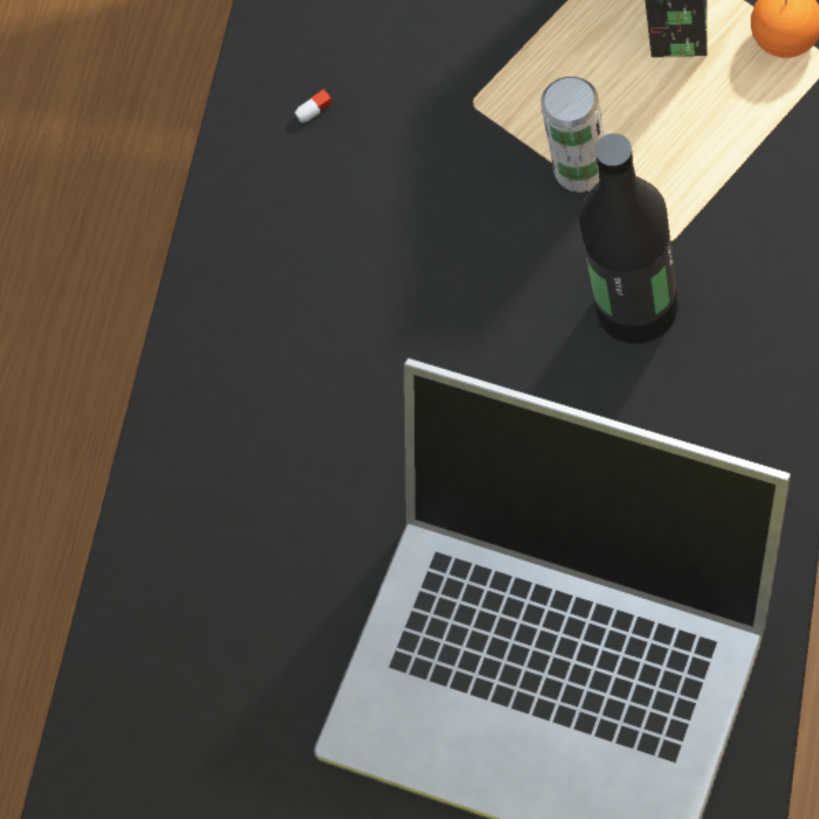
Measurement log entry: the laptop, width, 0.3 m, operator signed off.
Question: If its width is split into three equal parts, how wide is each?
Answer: 0.1 m

